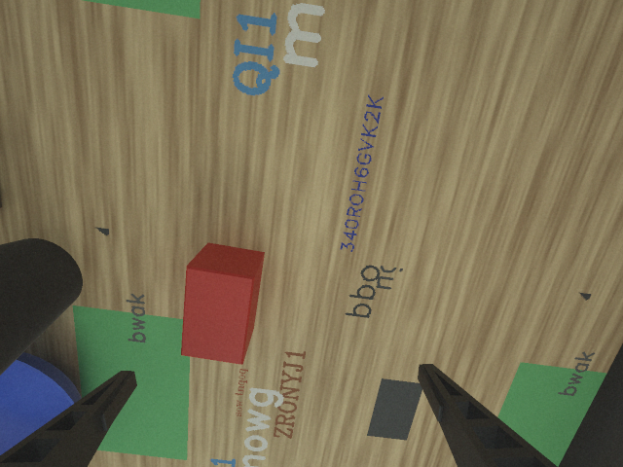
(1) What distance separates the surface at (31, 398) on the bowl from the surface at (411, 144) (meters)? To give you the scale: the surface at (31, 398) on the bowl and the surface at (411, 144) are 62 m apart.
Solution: 62 m can't be right. It looks like about 0.396 m.
